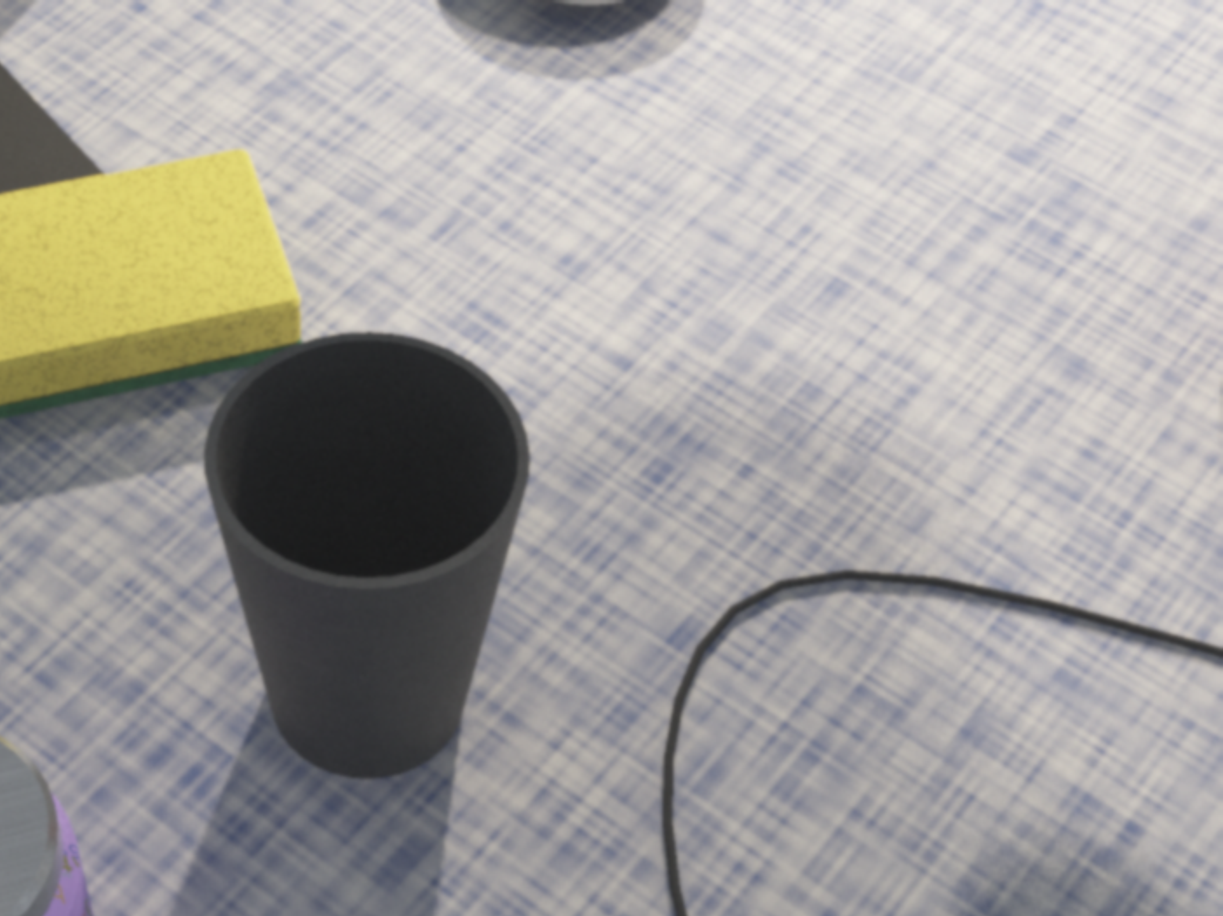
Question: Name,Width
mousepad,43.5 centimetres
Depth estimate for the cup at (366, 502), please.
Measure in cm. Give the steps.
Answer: Real size ~ 7.3 cm
Opposite edges: (238, 590), (519, 509)
Size in pixels = sqrt((519 - 238)**2 + (590 - 509)**2) = 292 px
Focal length ~ 2190 px
Depth = focal length * real size / size in pixels = 2190 * 7.3 / 292 = 54.8 cm
